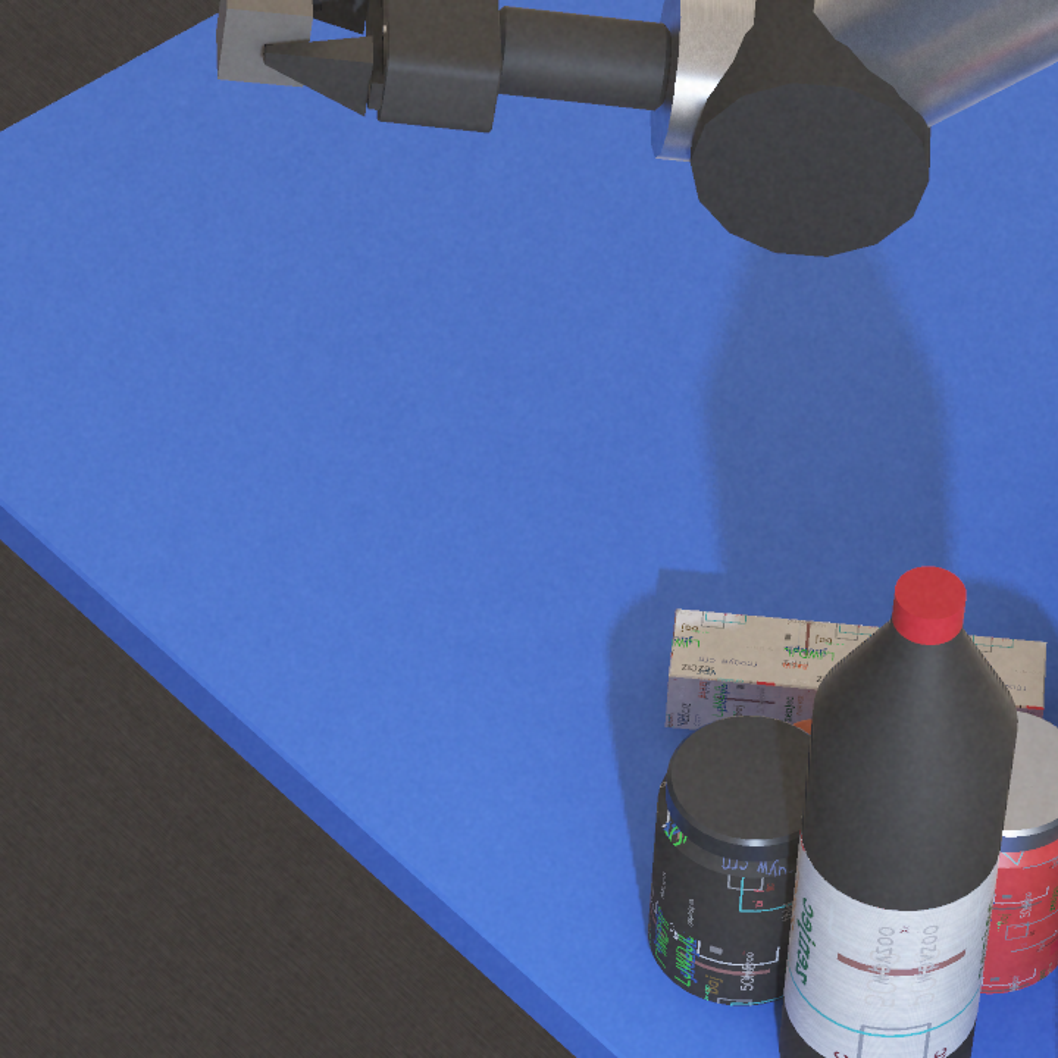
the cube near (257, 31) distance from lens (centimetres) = 256
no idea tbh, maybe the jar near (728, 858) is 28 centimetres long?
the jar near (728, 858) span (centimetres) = 13
